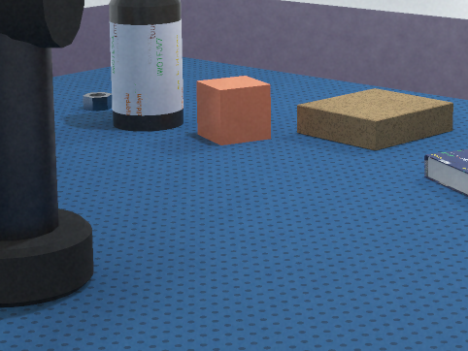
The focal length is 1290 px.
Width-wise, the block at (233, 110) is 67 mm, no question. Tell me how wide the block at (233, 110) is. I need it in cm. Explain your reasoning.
True size ≈ 6.7 cm (your figure)
Answer: 6.7 cm
